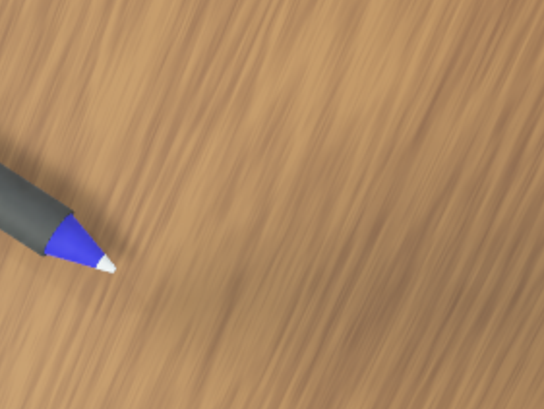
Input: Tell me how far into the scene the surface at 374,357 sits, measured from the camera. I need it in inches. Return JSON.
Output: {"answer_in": 6.3}
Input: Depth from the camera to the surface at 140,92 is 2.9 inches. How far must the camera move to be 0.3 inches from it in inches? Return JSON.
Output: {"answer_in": 2.6}
